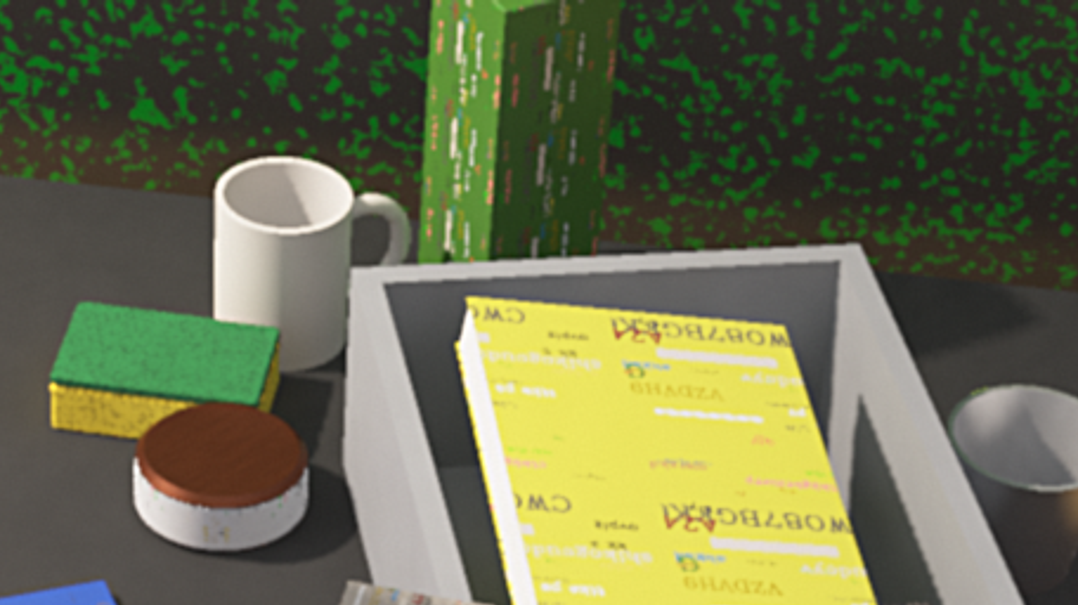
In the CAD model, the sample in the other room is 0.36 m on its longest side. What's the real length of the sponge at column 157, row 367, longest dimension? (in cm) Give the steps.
Distance from the camera ≈ 183.5 cm
Edge pixels: (56, 363), (272, 390)
Span in the image = √((272 - 56)² + (390 - 363)²) = 218 px
Focal length ≈ 3610 px
Actual span = distance from the camera × span in the image / focal length = 183.5 × 218 / 3610 = 11.1 cm
